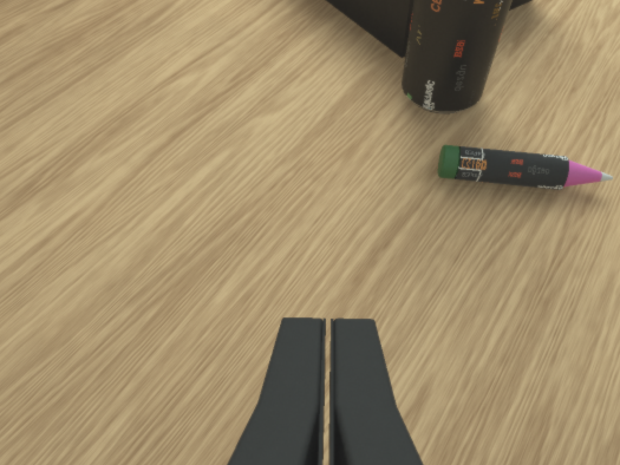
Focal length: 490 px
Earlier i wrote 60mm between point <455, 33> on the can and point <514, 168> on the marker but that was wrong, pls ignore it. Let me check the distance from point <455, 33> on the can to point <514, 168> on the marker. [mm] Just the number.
80
